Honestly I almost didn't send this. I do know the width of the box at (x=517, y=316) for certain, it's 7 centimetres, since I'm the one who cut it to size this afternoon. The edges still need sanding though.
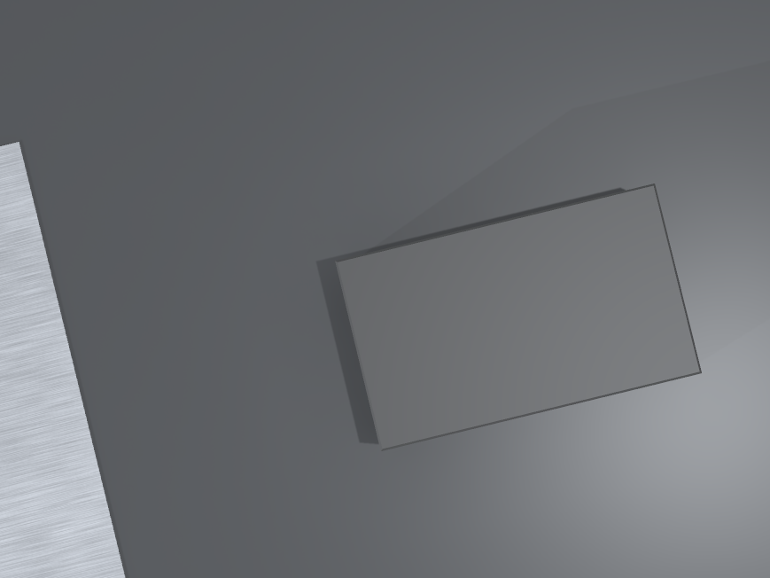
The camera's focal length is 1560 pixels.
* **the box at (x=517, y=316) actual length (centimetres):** 11.8
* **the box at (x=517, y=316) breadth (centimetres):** 7
